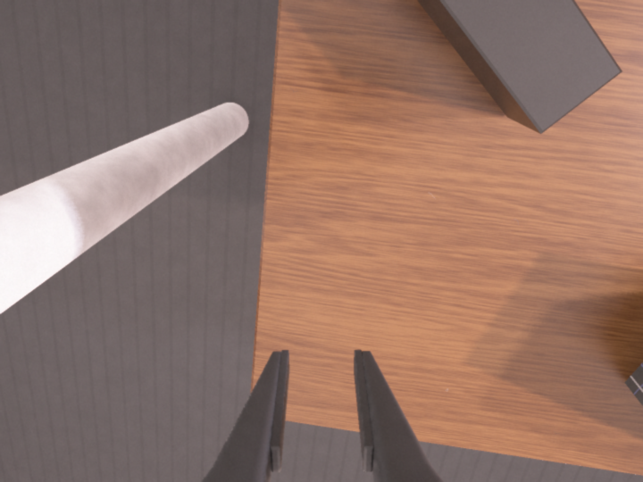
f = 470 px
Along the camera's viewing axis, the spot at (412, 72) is 0.28m out.
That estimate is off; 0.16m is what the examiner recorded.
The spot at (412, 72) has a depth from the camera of 0.16m.
